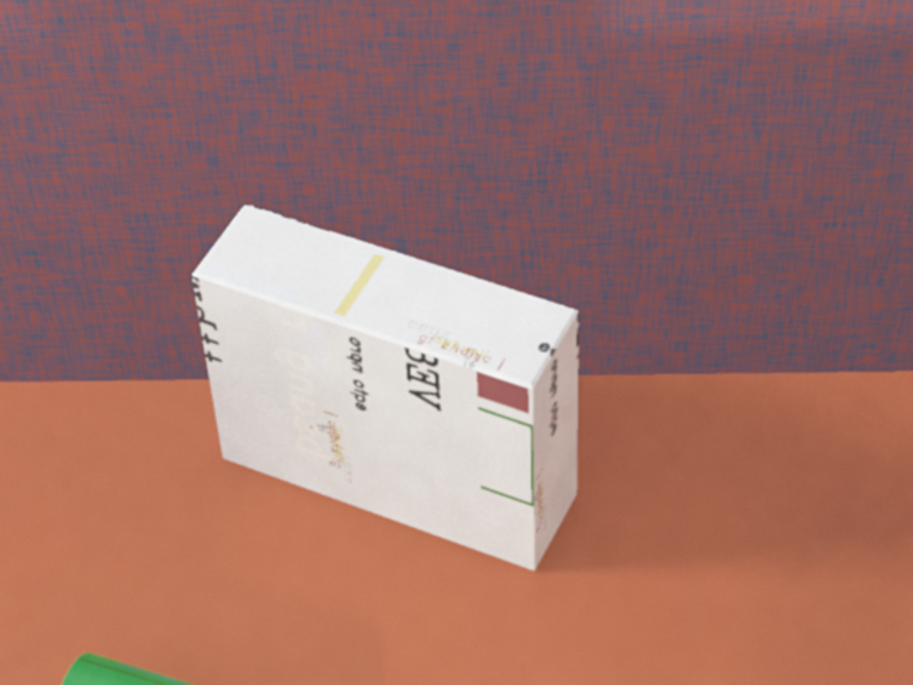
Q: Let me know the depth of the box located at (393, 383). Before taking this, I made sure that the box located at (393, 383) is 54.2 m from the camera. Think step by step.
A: 54.2 m can't be right, so I'll go by the picture.
Physical size ≈ 9.5 cm
Edge pixels: (200, 321), (577, 447)
Size in pixels = √((577 − 200)² + (447 − 321)²) = 397 px
Focal length ≈ 2290 px
Distance from the camera = focal length × physical size / size in pixels = 2290 × 9.5 / 397 = 54.8 cm
